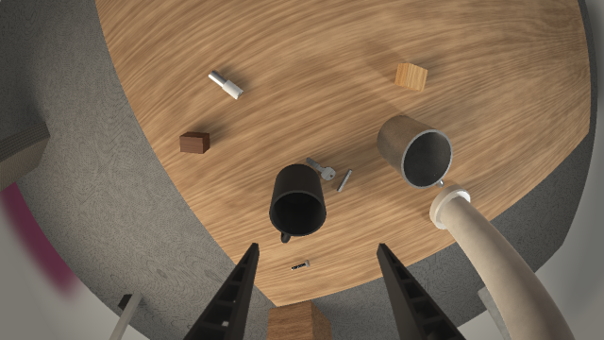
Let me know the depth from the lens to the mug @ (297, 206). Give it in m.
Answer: 0.326
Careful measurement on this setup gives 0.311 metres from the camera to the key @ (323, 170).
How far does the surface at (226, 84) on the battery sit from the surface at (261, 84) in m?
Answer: 0.047
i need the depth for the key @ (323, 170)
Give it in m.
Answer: 0.311
